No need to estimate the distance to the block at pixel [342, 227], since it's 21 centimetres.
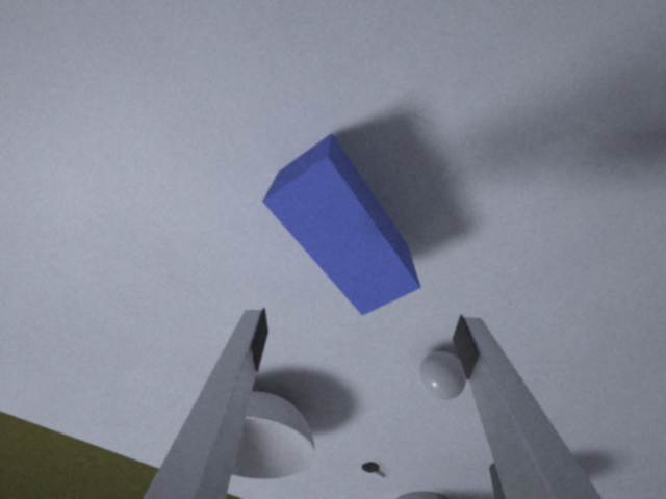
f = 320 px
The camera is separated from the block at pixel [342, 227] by 21 centimetres.
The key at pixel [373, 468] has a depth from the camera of 50.3 centimetres.
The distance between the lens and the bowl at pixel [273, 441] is 44.3 centimetres.
